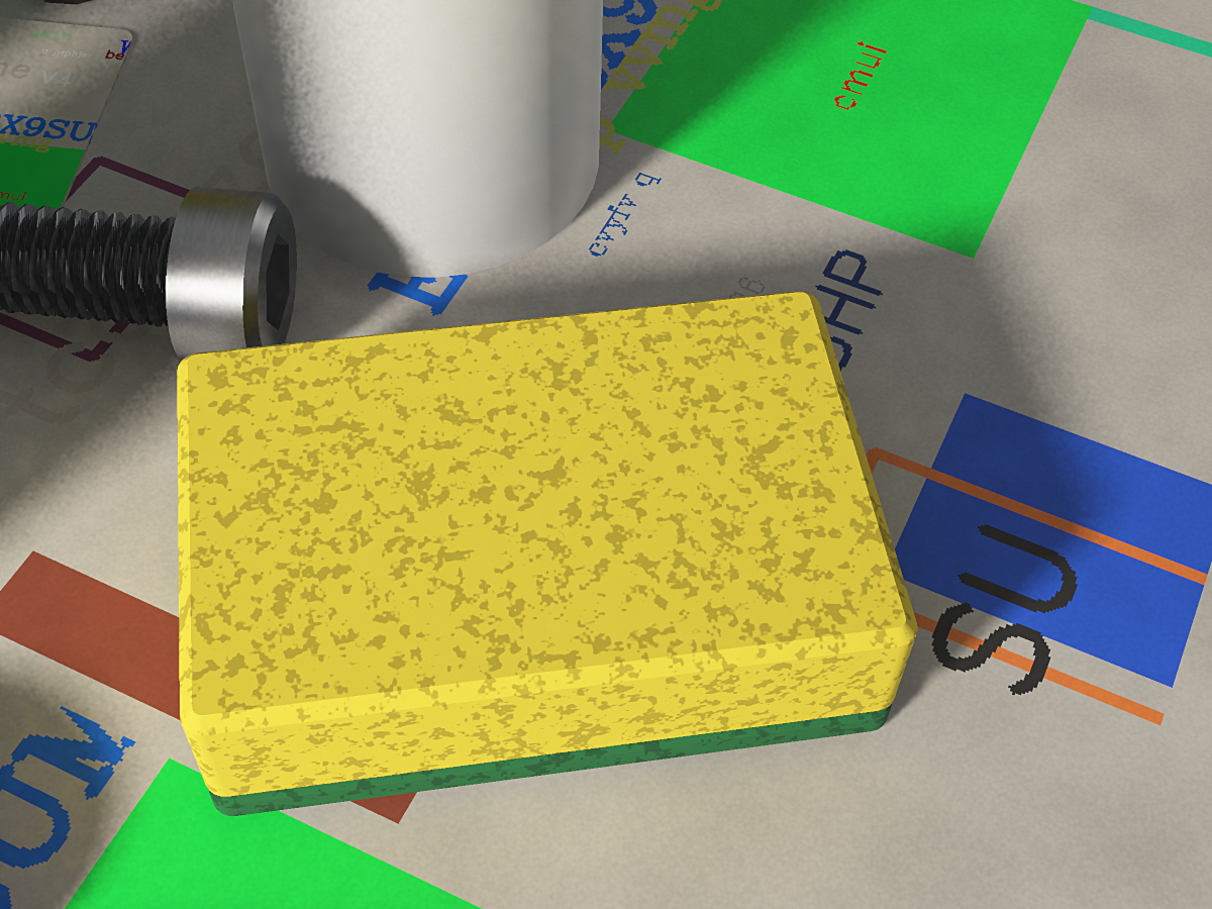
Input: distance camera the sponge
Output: ~24.5 cm.
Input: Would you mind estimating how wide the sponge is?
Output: ~7.2 cm.
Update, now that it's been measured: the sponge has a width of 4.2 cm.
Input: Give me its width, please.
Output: 4.2 cm.
